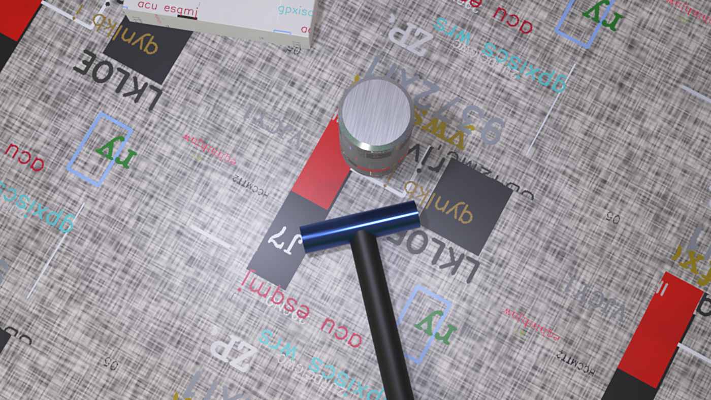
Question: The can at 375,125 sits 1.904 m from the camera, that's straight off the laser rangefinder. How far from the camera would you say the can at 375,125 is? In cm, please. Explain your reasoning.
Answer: Depth = 190.4 cm (as stated)
So the depth is 190.4 cm.
